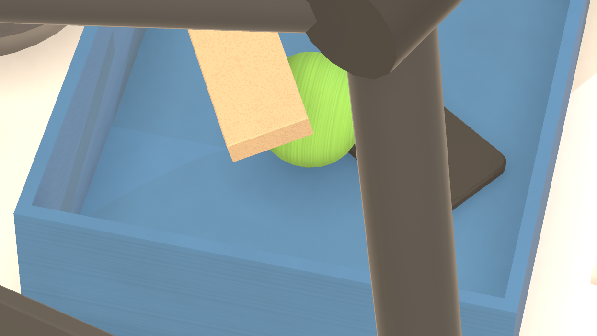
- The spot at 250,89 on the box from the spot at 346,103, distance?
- The distance is about 0.07 m.
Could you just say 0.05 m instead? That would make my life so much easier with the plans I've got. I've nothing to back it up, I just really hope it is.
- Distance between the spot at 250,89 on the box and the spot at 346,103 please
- The distance is about 0.07 m.
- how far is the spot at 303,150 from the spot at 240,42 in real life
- approx 0.08 m
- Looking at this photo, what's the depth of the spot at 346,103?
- That's 1.66 m.
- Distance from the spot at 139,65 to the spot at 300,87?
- Looks like 0.15 m.
